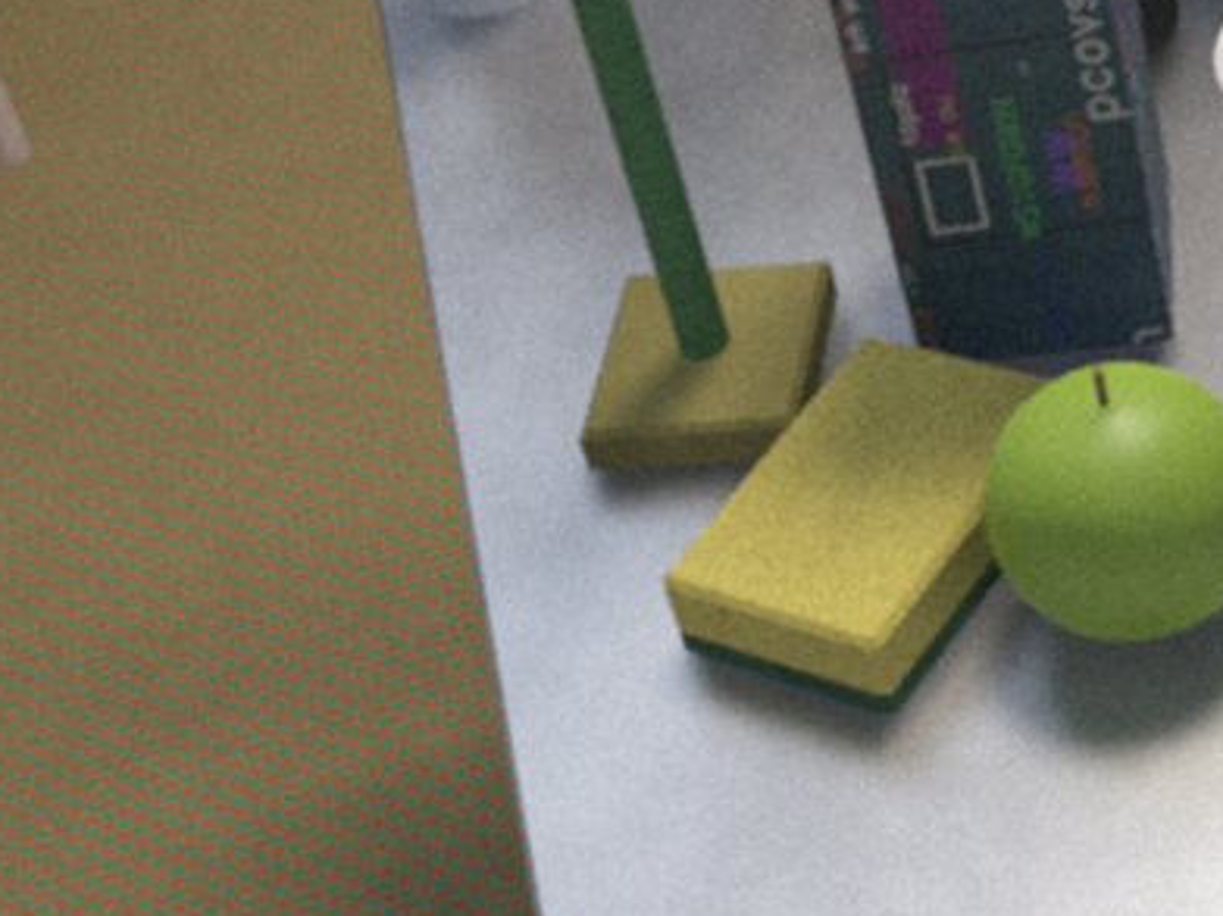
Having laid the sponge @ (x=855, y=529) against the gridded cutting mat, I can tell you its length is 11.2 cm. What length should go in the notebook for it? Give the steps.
True size = 11.2 cm (given)
No estimate is needed, so the answer is 11.2 cm.
